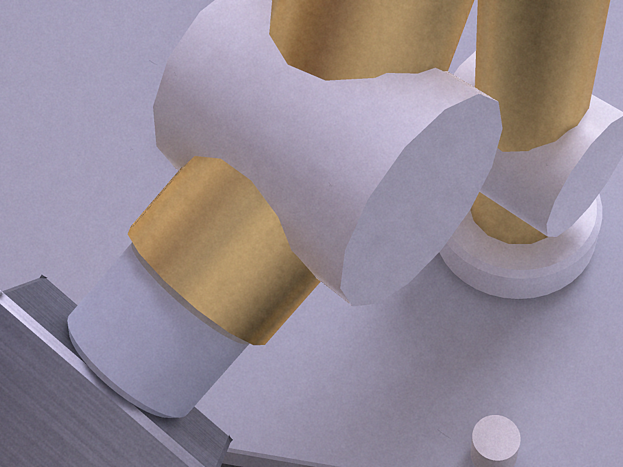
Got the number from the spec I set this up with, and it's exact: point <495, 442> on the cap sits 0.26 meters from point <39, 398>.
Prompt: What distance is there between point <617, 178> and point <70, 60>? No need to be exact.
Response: roughly 0.37 meters

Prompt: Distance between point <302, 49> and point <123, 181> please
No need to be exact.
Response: roughly 0.37 meters

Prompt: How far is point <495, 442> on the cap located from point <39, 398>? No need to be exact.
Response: 0.26 meters

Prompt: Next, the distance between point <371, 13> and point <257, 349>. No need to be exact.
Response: roughly 0.31 meters

